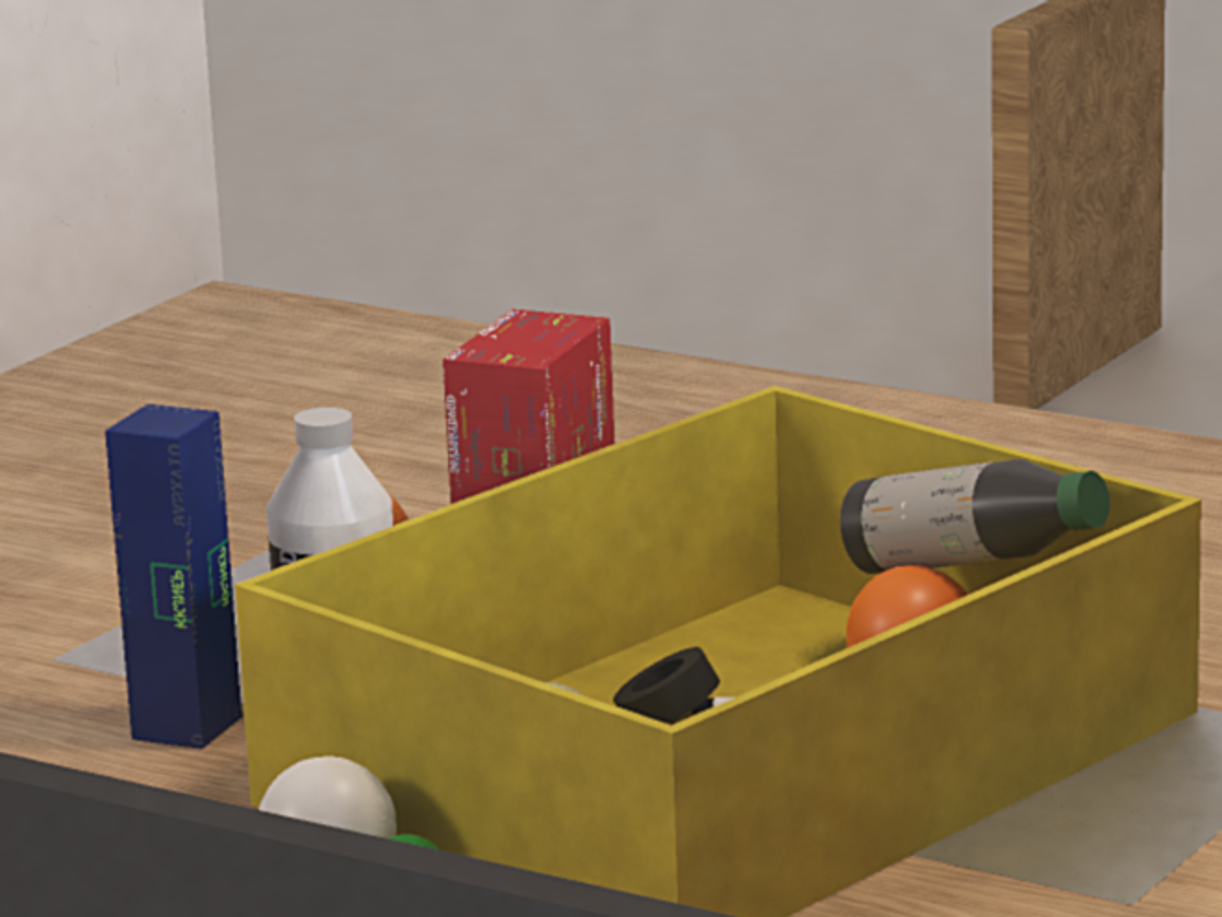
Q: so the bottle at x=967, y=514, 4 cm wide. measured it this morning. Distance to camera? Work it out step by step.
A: Real span ≈ 4.0 cm (given)
Edge pixels: (969, 465), (981, 562)
Apparent span = sqrt((981 - 969)^2 + (562 - 465)^2) = 98 px
Focal length ≈ 4280 px
Depth = focal length * real span / apparent span = 4280 * 4.0 / 98 = 174.7 cm
